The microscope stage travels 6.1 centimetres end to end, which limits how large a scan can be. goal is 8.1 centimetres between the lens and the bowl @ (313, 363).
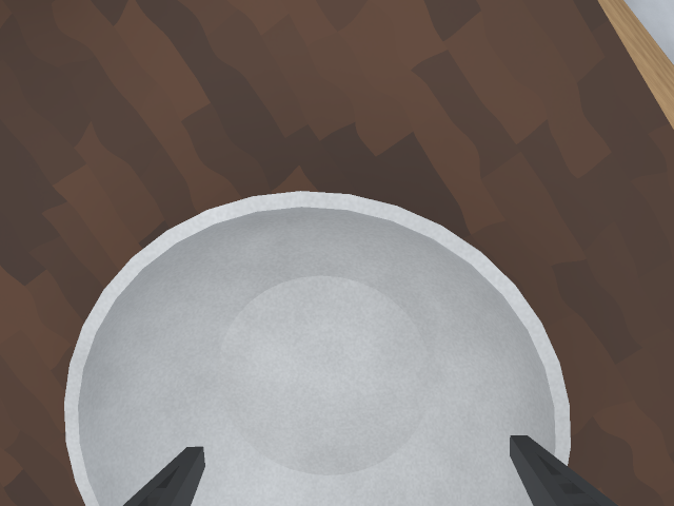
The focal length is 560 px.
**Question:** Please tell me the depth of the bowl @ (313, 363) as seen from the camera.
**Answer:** It's 14.7 centimetres away.

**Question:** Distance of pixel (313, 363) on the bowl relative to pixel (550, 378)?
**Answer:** Around 6.1 centimetres, point to point.

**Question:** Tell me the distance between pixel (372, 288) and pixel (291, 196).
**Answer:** About 4.4 centimetres.

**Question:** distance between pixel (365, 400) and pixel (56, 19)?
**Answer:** The distance is about 12.3 centimetres.

